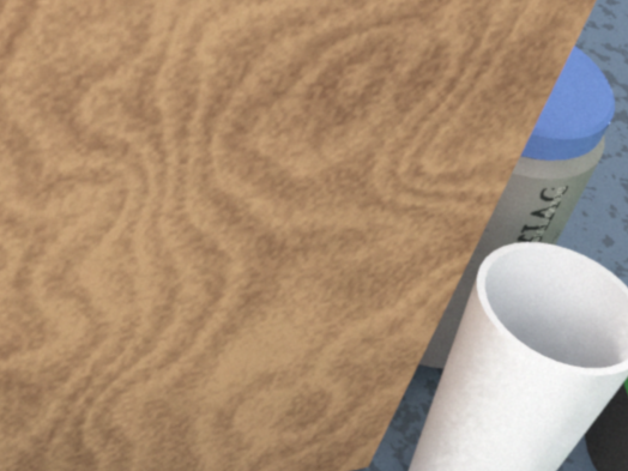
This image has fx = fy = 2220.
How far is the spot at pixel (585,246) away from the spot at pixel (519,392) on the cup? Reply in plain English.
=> Close to 23.1 centimetres.
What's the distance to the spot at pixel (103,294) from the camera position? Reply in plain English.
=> It's roughly 71.5 centimetres from the lens.
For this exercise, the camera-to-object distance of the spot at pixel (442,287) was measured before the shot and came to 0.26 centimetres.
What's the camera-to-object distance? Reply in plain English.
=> That 0.26 centimetres doesn't fit this picture. I'd estimate 81.6 centimetres.
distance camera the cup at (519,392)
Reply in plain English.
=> Approximately 81.1 centimetres.
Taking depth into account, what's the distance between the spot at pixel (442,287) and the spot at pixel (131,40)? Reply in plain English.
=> 22 centimetres
